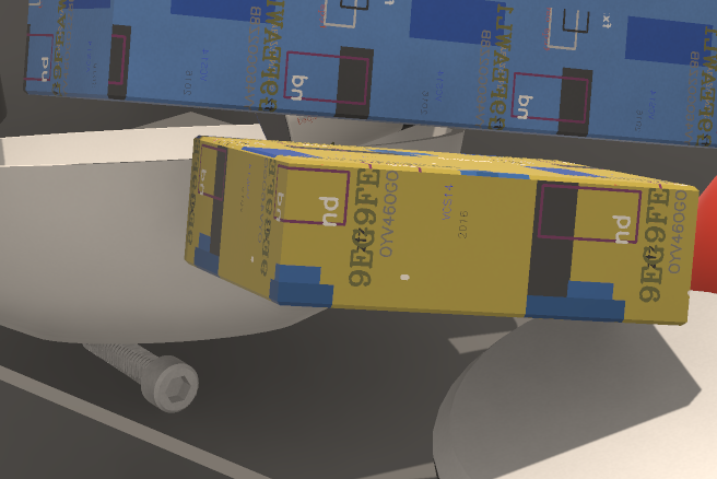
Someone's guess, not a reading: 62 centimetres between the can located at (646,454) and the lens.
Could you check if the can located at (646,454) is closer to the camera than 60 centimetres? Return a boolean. True
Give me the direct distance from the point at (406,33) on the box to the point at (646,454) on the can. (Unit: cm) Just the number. 12
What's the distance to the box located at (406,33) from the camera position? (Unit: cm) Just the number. 58
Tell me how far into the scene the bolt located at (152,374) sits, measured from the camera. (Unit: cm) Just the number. 62
